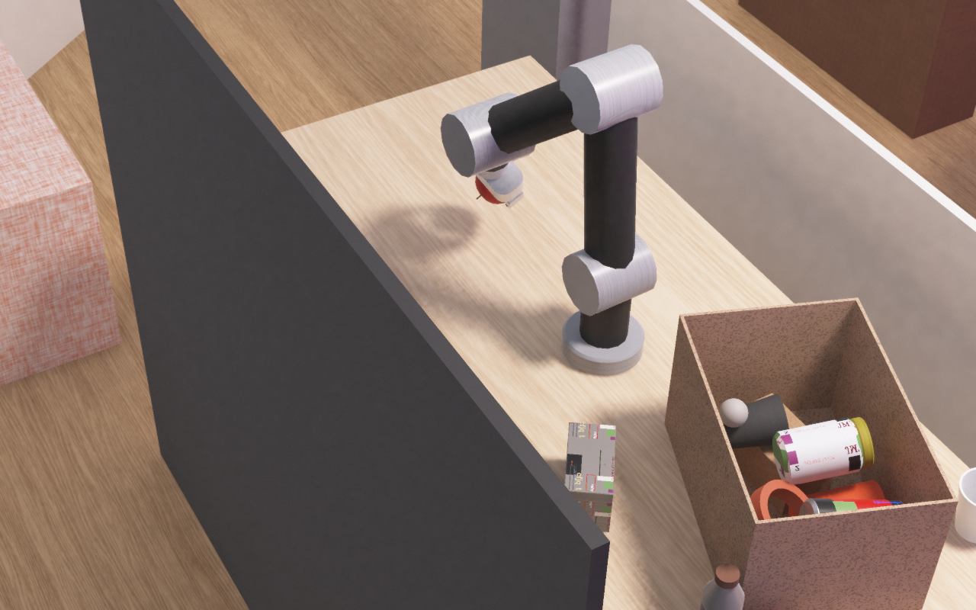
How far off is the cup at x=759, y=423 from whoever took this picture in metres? I'd say 2.16 m.
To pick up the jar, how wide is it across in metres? 0.07 m, roughly.
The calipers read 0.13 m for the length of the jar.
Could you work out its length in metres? It's 0.13 m long.
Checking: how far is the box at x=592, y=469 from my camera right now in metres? 2.18 m from the camera.
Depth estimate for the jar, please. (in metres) 2.1 m.
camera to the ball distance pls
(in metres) The camera is 2.15 m from the ball.
